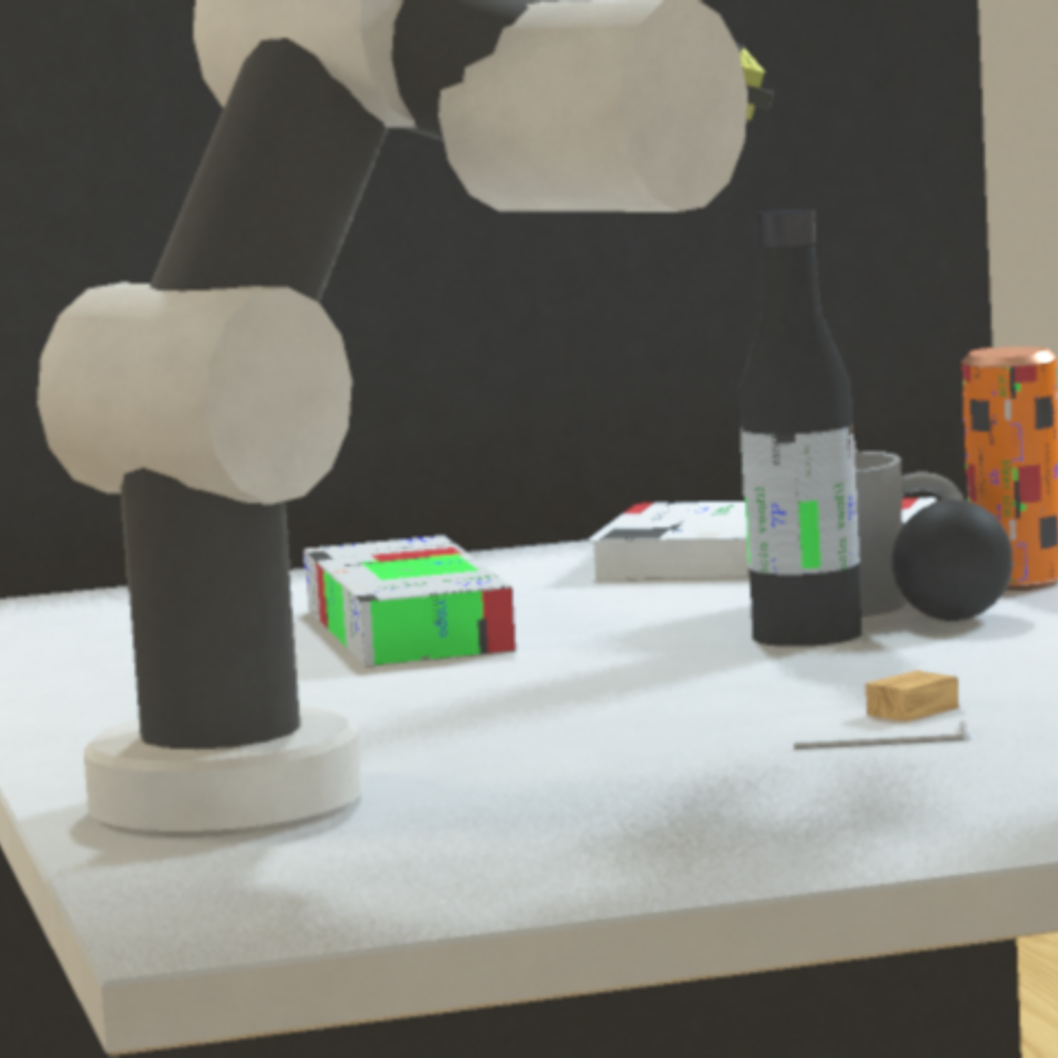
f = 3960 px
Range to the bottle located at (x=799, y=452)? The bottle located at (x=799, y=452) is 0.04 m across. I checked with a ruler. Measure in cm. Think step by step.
True span ~ 4.0 cm, as given
Endpoints: (741, 431), (851, 425)
Span in pixels = sqrt((851 - 741)**2 + (431 - 425)**2) = 110 px
Distance = focal length * true span / span in pixels = 3960 * 4.0 / 110 = 144.0 cm
